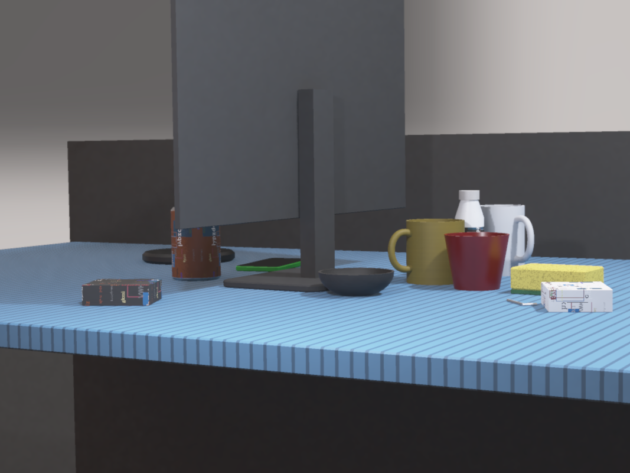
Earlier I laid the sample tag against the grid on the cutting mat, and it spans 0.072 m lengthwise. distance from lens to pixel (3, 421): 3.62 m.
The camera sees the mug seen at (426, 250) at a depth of 1.62 m.
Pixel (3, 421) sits 3.62 m from the camera.
